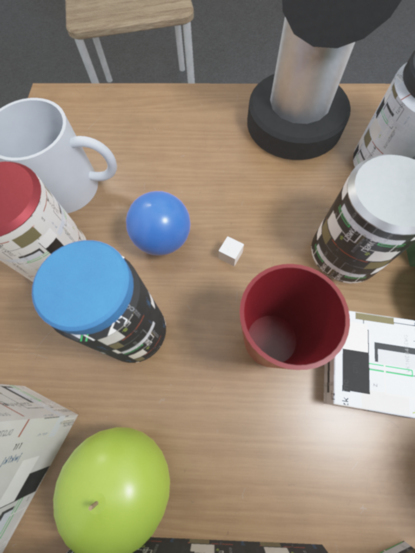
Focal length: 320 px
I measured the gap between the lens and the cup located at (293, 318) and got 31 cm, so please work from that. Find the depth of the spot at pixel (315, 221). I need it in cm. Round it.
37 cm
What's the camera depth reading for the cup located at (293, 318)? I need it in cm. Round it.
31 cm
